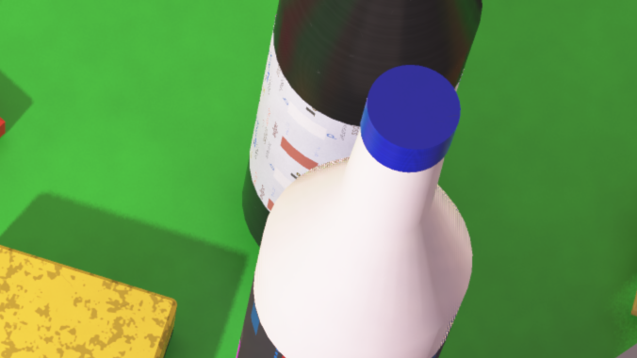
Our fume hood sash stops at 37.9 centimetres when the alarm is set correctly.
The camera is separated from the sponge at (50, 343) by 102.8 centimetres.
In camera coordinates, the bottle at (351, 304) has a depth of 86.2 centimetres.
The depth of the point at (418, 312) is 87 centimetres.
